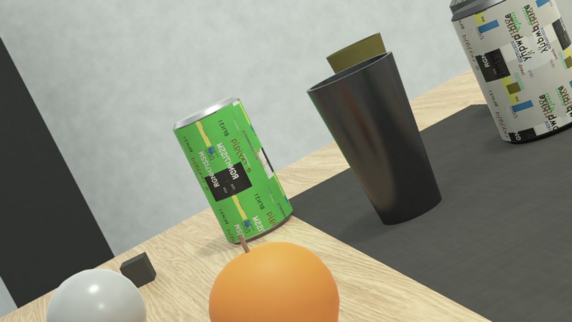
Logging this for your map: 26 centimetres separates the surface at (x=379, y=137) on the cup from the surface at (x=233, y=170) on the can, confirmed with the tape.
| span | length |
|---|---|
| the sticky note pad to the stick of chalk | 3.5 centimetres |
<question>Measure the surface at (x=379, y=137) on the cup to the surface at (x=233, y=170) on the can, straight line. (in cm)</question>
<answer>26 centimetres</answer>
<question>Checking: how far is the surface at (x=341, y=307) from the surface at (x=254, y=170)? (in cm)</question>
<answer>36.1 centimetres</answer>
